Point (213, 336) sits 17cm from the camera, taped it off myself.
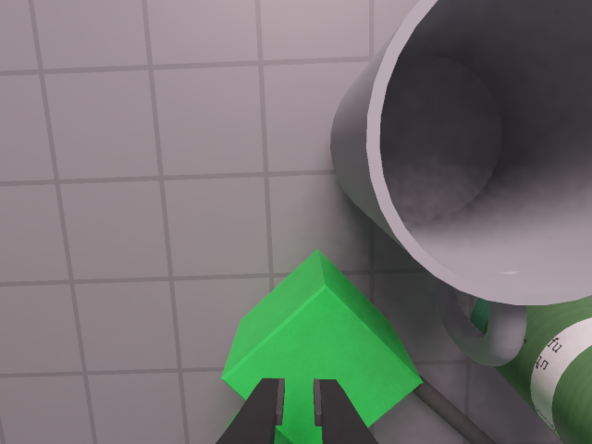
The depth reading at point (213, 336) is 17cm.
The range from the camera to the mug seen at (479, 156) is 15cm.
